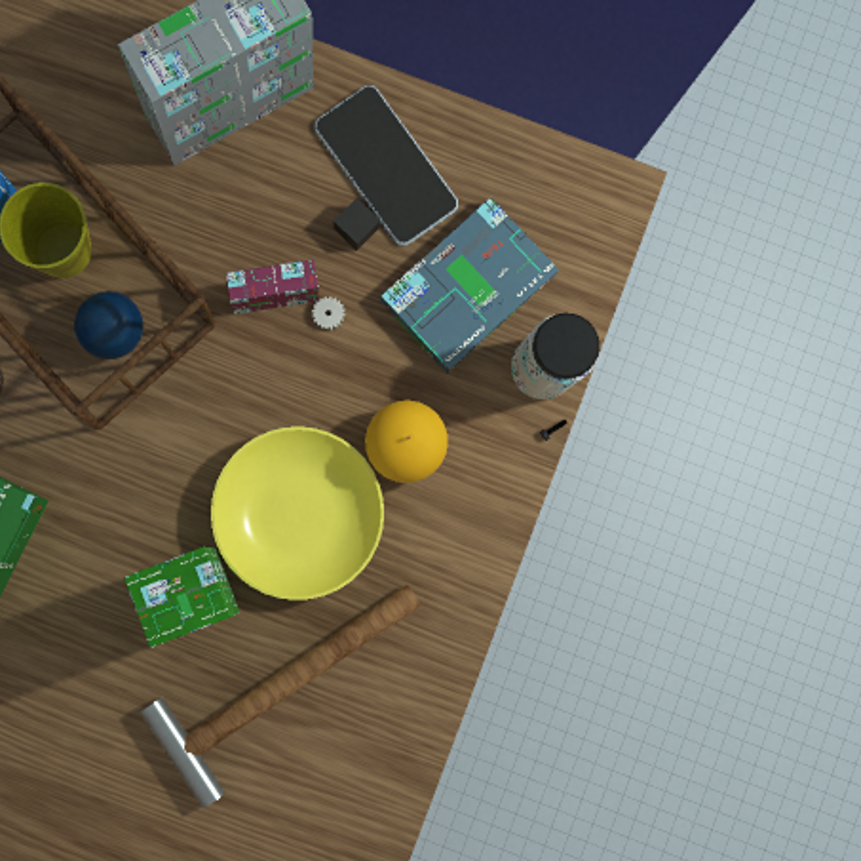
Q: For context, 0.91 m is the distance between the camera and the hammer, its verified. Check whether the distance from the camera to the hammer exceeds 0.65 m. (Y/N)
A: Y
